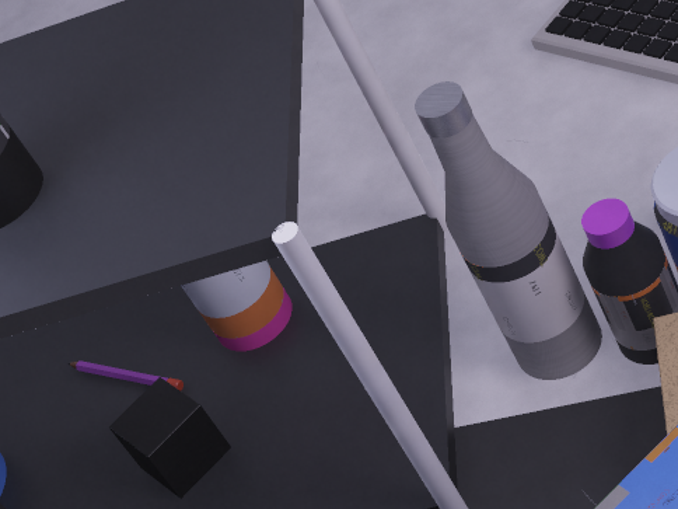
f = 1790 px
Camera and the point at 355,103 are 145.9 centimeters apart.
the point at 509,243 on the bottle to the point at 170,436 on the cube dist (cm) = 27.1
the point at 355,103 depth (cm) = 145.9
